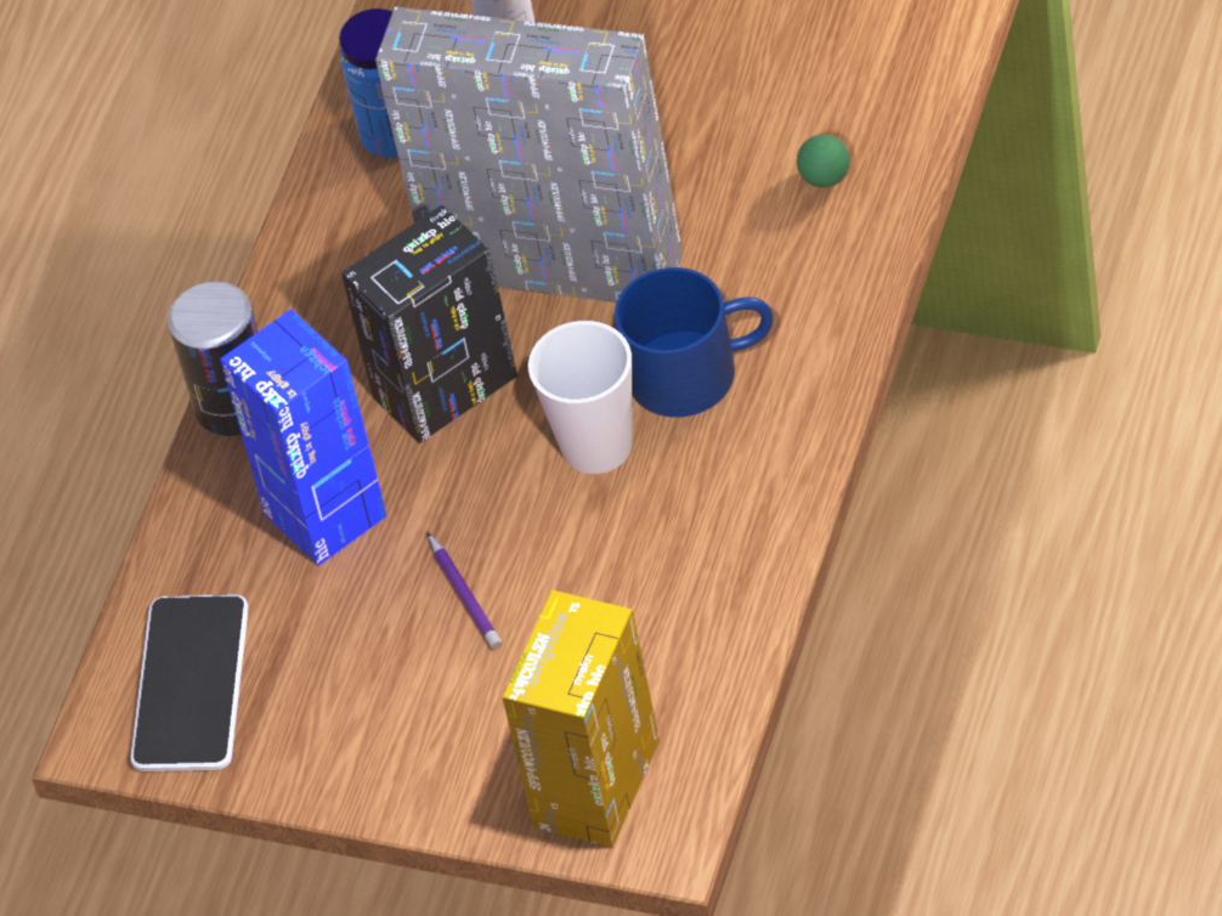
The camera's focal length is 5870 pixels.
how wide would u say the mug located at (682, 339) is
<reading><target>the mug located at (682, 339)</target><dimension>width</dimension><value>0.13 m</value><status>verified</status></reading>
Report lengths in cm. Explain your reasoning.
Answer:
True span = 13.0 cm, as given
Answer: 13.0 cm
